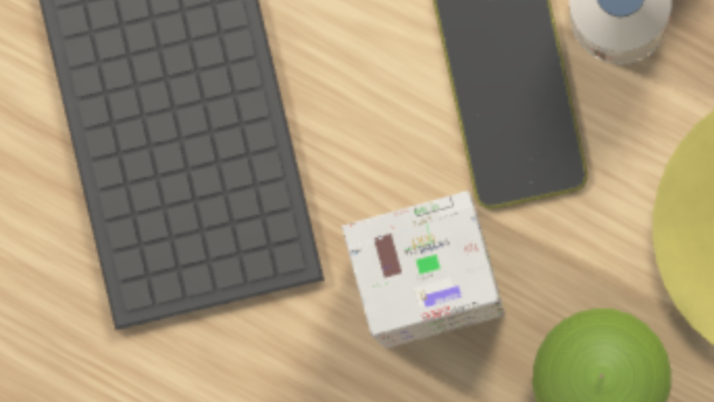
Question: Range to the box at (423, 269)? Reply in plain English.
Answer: 3.41 m or so.

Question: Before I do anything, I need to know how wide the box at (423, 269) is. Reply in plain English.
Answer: Around 0.08 m, I'd say.

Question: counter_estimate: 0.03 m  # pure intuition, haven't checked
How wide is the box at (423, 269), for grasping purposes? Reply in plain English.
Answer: My estimate is 0.08 m.

